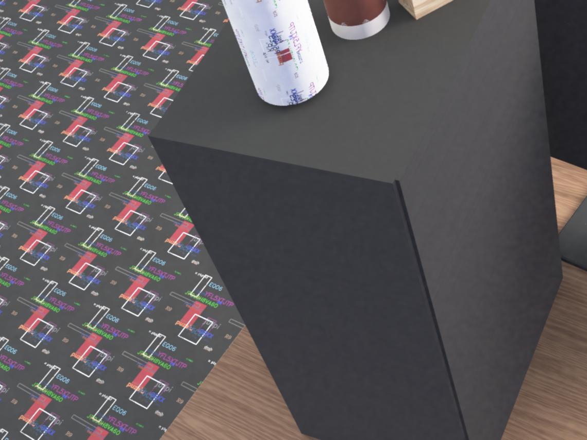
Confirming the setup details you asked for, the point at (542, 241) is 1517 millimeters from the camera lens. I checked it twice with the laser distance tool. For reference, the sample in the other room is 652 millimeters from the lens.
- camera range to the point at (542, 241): 1517 millimeters
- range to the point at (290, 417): 1640 millimeters
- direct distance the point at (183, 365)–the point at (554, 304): 1327 millimeters
